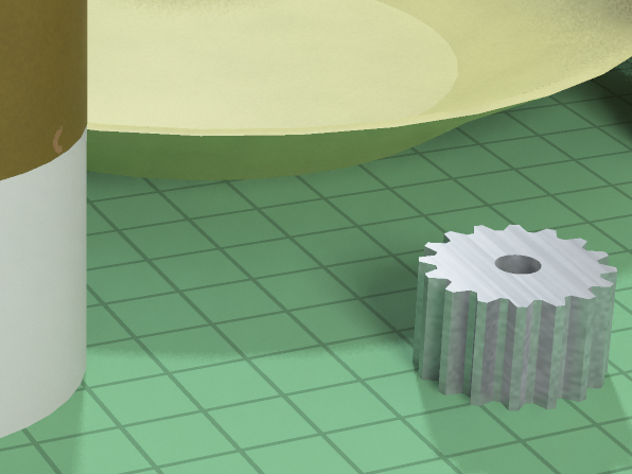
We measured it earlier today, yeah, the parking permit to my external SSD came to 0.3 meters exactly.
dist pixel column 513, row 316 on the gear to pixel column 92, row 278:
0.079 meters
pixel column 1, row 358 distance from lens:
0.359 meters
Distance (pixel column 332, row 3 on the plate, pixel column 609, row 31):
0.077 meters
